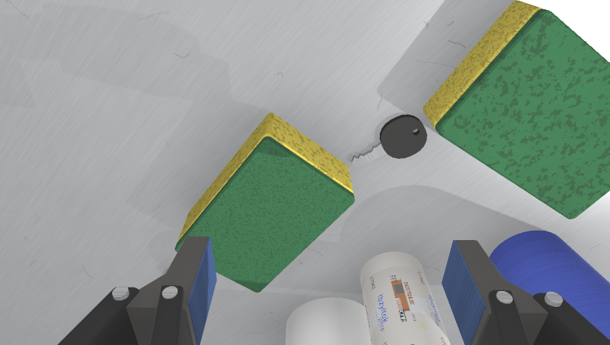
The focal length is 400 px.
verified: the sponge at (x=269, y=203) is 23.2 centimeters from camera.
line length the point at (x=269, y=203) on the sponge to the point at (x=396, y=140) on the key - 9 centimeters
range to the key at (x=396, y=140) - 25.1 centimeters
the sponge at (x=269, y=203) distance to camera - 23.2 centimeters
